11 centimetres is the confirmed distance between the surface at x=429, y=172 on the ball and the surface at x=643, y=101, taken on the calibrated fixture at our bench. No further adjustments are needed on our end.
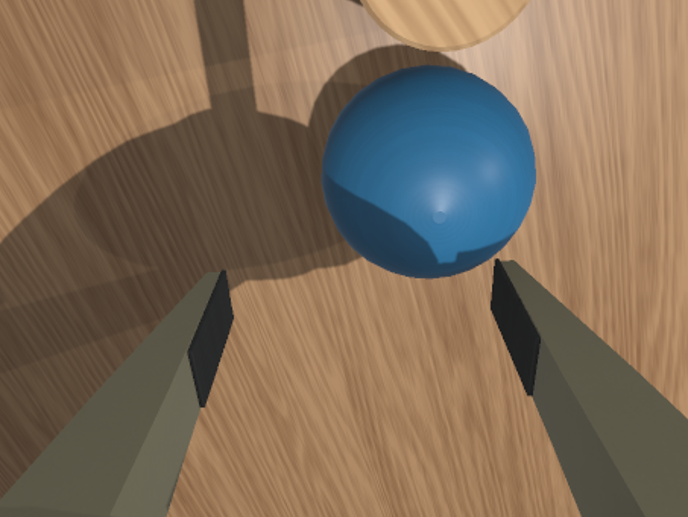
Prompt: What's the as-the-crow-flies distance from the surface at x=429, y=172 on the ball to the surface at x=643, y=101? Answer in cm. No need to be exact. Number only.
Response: 11

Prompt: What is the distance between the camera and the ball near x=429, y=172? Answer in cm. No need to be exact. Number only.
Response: 14

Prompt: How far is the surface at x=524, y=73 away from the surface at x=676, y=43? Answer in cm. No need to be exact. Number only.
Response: 5

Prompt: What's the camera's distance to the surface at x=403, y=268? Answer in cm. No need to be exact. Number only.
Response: 16

